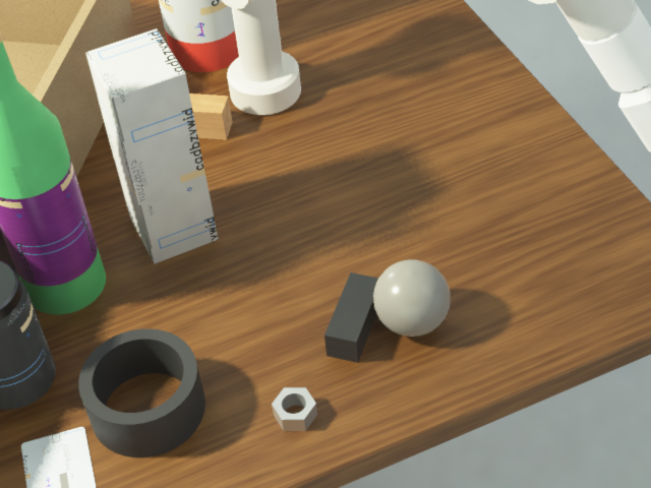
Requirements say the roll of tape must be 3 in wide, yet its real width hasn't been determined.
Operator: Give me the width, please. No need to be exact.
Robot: 4 in.
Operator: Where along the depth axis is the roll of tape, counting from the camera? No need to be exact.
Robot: 42 in.
